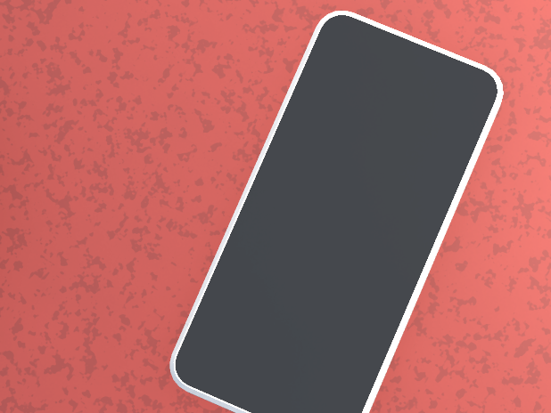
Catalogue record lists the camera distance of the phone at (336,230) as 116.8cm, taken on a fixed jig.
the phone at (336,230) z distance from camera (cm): 116.8
